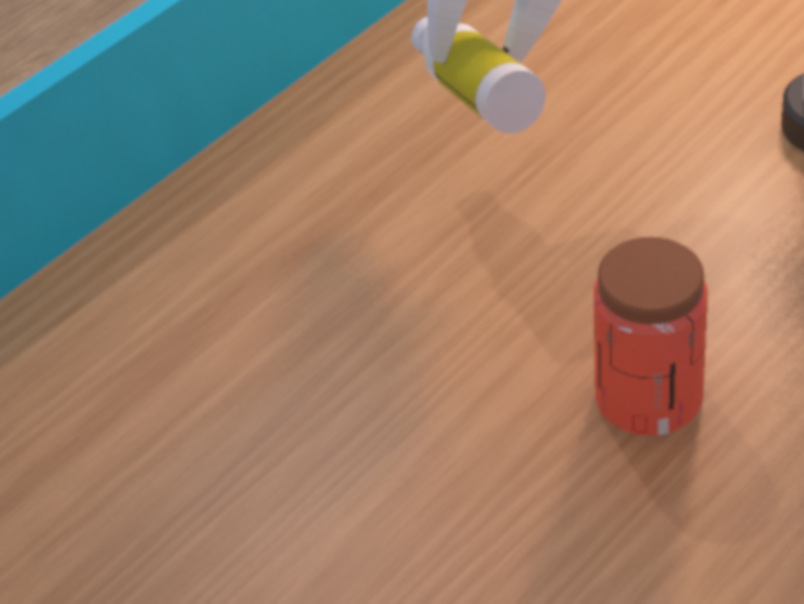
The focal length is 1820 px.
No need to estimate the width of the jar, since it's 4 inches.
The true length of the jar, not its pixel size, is 8 inches.
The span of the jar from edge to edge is 4 inches.
